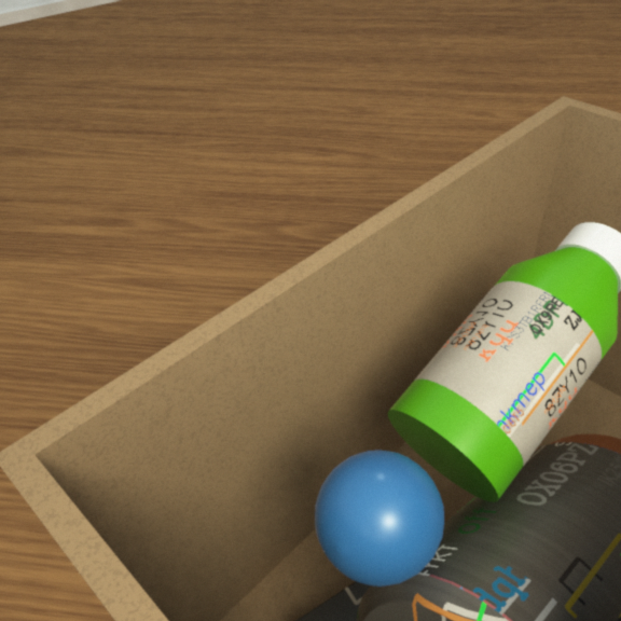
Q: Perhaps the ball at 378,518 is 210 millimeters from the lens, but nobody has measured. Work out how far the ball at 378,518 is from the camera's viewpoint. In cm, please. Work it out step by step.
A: Actual size ≈ 3.8 cm
Opposite edges: (321, 546), (437, 489)
Size in pixels = √((437 − 321)² + (546 − 489)²) = 129 px
Focal length ≈ 610 px
Distance = focal length × actual size / size in pixels = 610 × 3.8 / 129 = 18.0 cm
